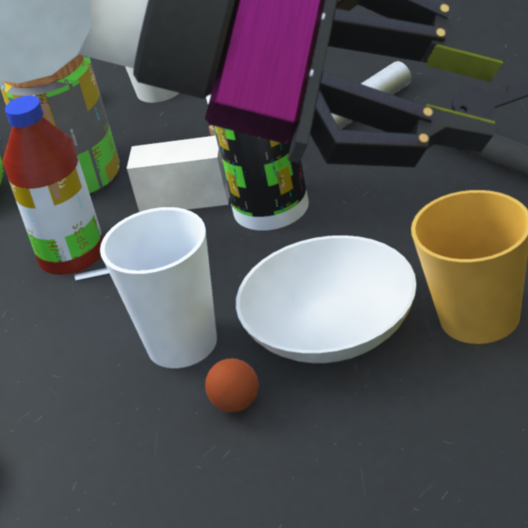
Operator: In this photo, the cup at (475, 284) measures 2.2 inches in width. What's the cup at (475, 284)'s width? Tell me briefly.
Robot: 2.2 inches
